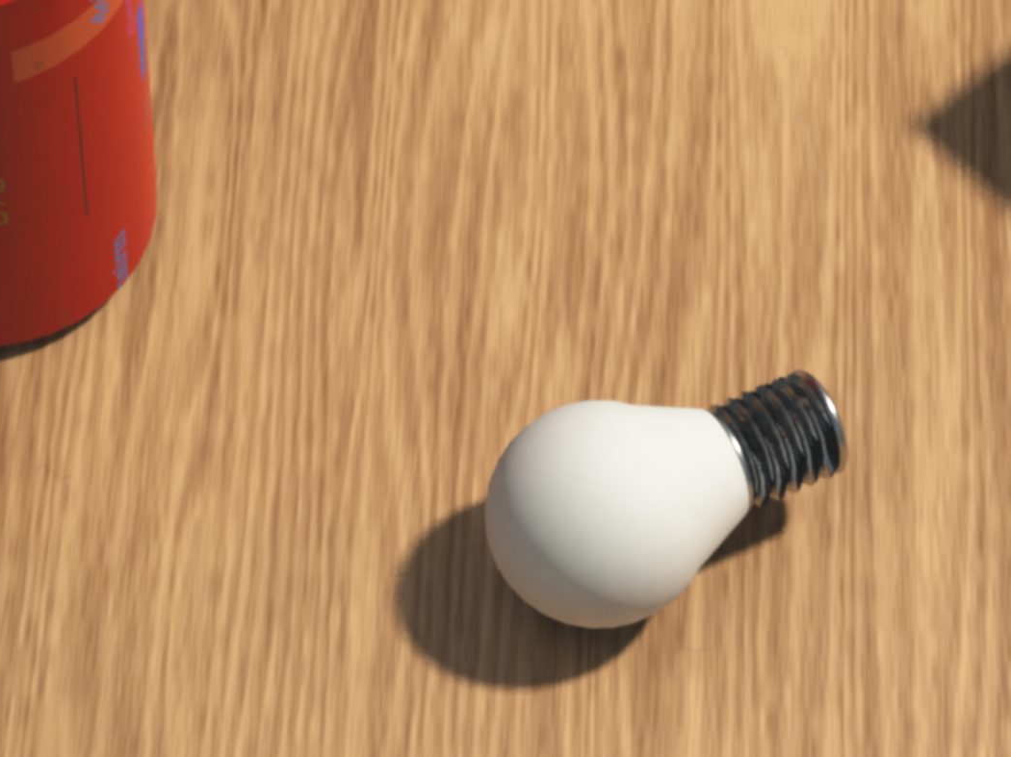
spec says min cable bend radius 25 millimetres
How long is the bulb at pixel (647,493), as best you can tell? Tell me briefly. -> It comes to about 77 millimetres.
